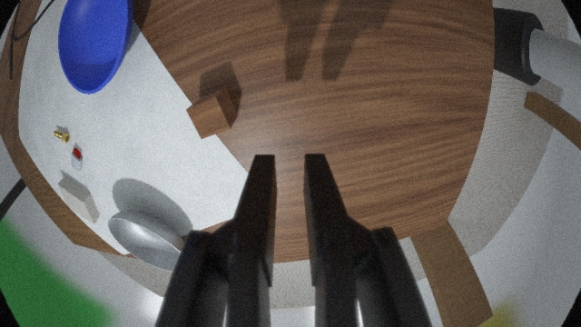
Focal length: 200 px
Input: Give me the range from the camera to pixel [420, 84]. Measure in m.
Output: 0.124 metres.
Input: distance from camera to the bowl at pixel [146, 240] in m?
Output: 0.231 metres.
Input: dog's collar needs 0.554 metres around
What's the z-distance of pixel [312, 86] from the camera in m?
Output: 0.129 metres.
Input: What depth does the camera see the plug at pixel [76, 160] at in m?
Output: 0.142 metres.
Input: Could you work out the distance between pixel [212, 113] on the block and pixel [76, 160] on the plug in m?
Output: 0.225 metres.
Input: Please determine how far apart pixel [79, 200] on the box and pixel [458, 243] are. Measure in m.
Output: 2.624 metres.
